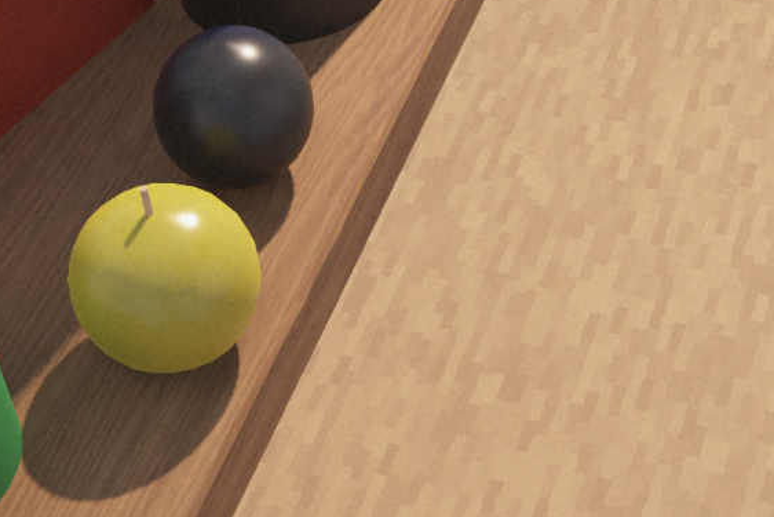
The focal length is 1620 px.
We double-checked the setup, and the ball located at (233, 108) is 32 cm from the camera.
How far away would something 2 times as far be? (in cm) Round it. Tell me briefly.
That comes to 64 cm.
